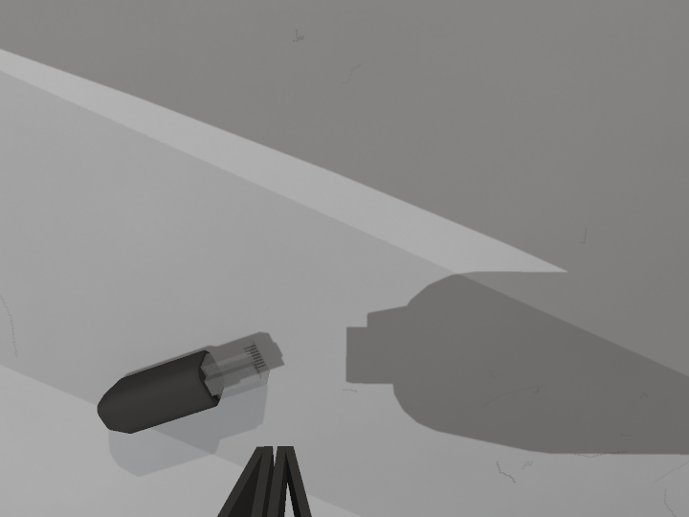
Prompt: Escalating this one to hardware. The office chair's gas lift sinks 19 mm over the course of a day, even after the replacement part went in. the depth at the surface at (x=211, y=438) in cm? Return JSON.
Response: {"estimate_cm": 18.5}

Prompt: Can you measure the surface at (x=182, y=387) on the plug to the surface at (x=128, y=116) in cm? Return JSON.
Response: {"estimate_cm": 7.2}

